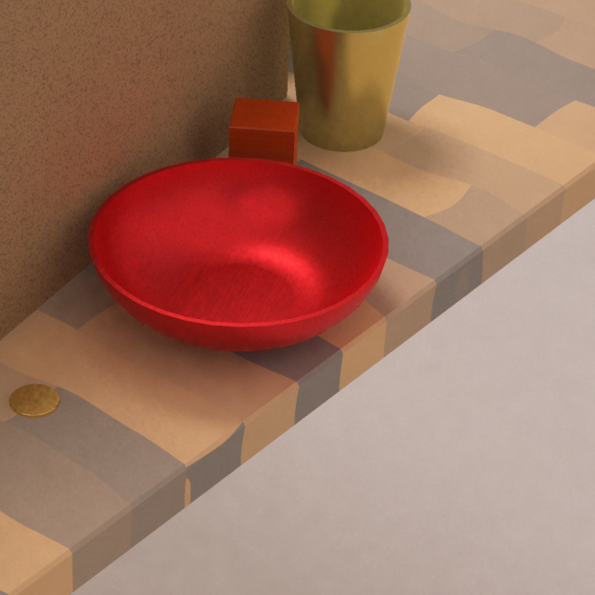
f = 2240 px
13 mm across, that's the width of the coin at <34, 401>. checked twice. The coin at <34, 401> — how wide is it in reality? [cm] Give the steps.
True size = 1.3 cm (your figure)
No estimate is needed, so the answer is 1.3 cm.
